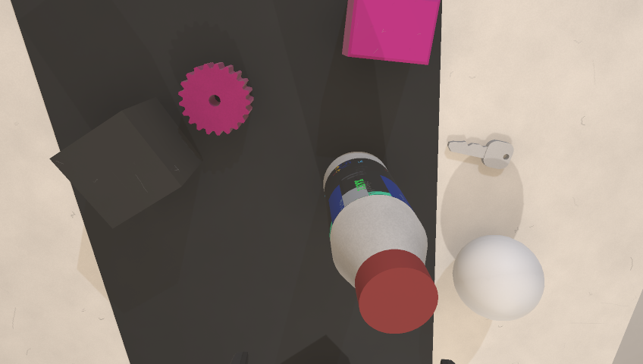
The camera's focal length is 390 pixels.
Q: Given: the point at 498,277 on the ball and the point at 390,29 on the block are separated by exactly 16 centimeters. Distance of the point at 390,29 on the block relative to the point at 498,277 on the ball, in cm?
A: 16 centimeters.
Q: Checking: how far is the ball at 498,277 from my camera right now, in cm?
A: 23.8 centimeters.
